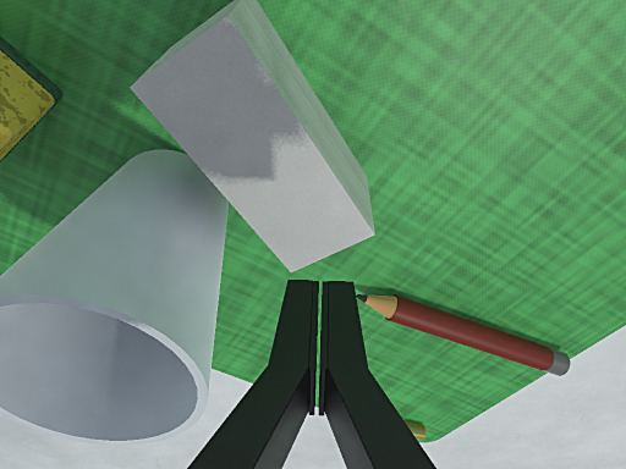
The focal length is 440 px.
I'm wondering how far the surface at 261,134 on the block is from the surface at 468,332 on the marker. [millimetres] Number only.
170
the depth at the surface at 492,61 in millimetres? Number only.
168
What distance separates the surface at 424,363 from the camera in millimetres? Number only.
283
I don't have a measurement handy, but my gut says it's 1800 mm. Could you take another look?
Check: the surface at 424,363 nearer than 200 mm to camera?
No.
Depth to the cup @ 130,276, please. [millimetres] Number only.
122
